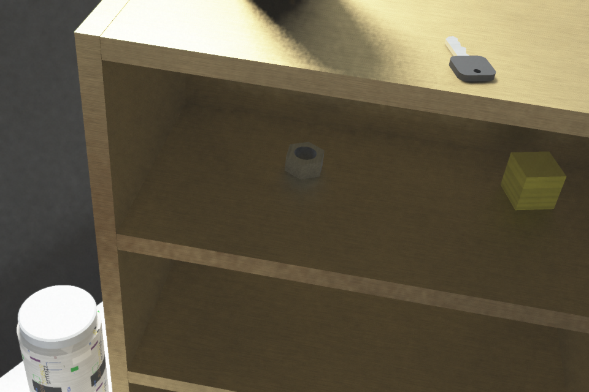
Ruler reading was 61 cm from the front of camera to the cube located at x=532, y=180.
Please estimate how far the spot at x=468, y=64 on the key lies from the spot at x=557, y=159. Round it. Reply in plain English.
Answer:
Measured in 3D, the distance from the spot at x=468, y=64 on the key to the spot at x=557, y=159 is 26 cm.
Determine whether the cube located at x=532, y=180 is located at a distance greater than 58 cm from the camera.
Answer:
Yes
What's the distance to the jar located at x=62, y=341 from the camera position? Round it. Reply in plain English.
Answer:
The distance from the camera to the jar located at x=62, y=341 is 89 cm.
